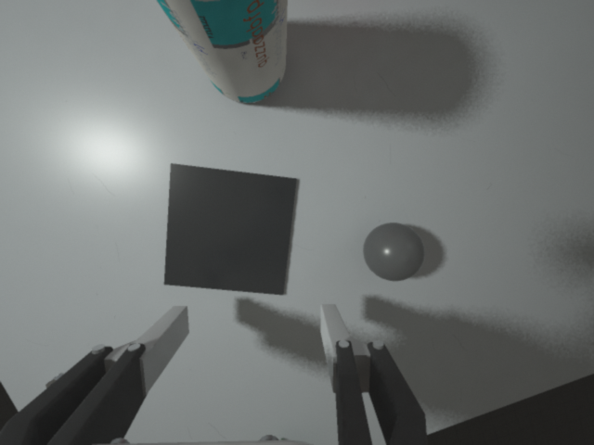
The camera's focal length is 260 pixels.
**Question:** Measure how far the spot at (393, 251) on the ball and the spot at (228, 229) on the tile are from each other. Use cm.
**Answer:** It comes to 11.3cm.

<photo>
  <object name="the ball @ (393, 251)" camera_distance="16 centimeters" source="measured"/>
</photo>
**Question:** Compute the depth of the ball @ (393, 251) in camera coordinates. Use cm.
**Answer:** 16cm from the camera.

